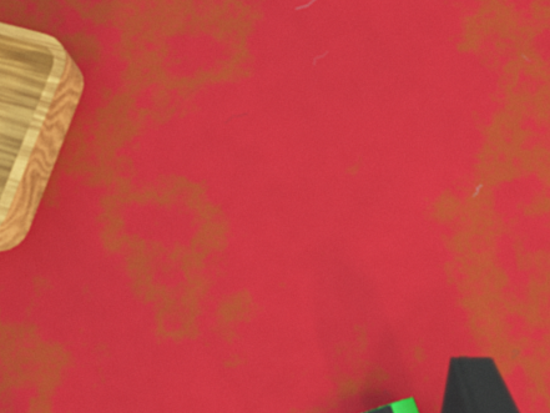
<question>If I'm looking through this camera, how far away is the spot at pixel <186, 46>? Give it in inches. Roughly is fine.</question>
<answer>14</answer>
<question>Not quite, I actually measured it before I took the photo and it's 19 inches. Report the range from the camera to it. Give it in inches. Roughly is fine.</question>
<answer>19</answer>
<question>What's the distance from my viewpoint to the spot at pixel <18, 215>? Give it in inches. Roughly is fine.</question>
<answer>18</answer>
